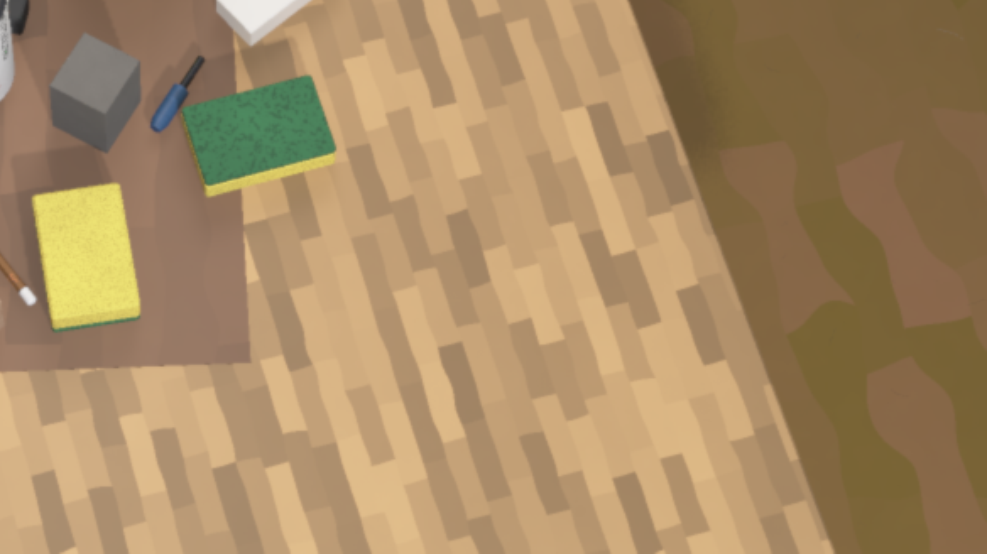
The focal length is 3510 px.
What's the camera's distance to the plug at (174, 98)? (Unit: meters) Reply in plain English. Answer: The plug at (174, 98) sits 2.51 m from the camera.
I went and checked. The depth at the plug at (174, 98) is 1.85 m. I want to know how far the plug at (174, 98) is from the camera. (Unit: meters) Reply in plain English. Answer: The plug at (174, 98) is at a depth of 1.85 m.
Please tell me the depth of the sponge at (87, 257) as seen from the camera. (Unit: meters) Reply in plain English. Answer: The distance between the lens and the sponge at (87, 257) is 1.8 m.
